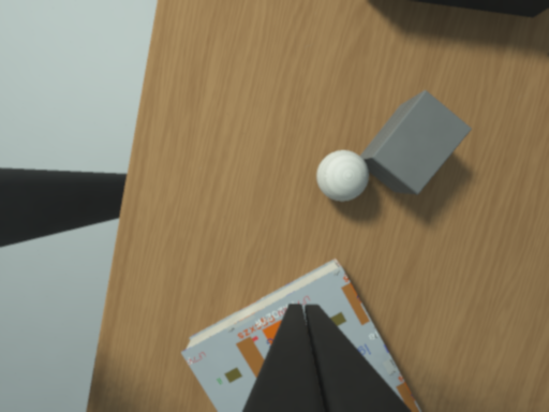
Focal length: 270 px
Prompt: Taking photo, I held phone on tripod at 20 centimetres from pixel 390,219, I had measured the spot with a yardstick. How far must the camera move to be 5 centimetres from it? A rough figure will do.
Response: 15 centimetres

